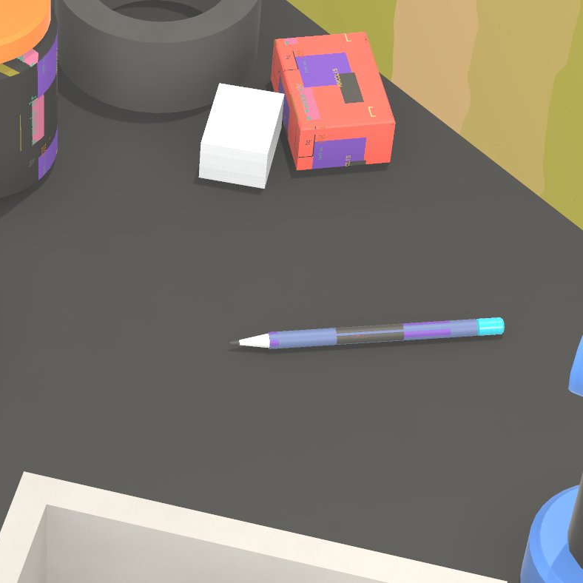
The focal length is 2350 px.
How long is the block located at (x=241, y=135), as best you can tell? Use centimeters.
5.2 centimetres.
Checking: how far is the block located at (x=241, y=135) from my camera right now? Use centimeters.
It's 118.2 centimetres away.
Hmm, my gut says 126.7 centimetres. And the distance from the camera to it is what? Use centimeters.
118.2 centimetres.
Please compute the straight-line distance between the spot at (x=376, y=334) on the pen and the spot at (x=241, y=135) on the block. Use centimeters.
Roughly 13.4 centimetres in a straight line.
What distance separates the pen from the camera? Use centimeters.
Roughly 111.2 centimetres from the viewpoint.
